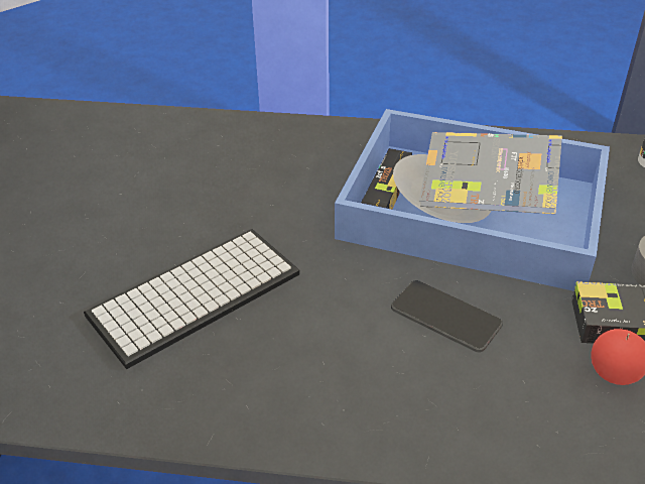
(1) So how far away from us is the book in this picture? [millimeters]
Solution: 1253mm
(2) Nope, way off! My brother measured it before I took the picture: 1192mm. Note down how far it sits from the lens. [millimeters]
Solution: 1192mm
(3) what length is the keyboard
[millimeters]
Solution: 284mm
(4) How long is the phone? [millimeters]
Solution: 144mm
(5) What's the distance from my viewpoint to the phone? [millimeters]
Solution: 1072mm
